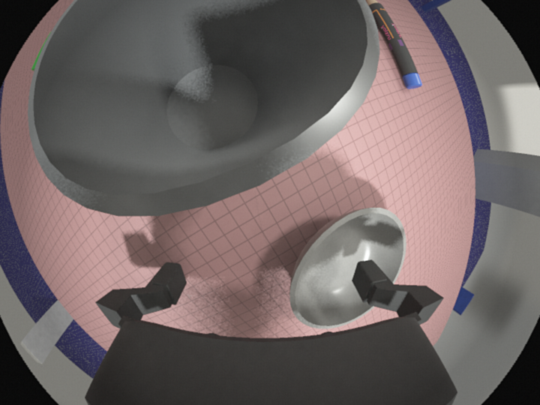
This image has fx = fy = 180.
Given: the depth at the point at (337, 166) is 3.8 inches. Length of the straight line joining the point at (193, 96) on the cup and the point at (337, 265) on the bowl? 5 inches.
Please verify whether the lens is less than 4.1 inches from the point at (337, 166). Yes.
